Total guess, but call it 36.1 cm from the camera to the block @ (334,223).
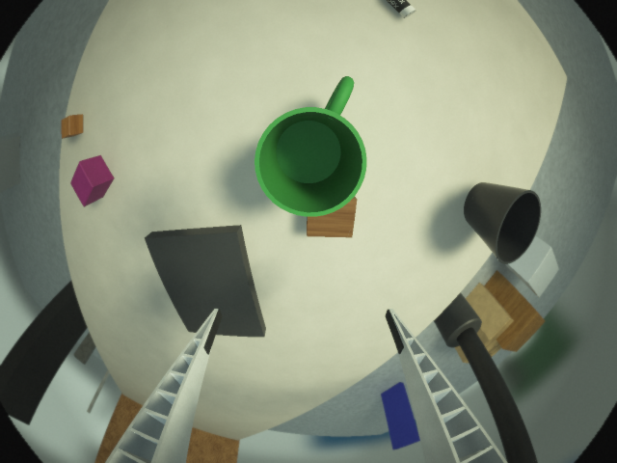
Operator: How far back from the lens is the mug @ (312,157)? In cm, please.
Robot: 21
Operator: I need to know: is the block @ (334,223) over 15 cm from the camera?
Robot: yes
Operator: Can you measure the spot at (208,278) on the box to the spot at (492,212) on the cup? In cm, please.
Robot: 34
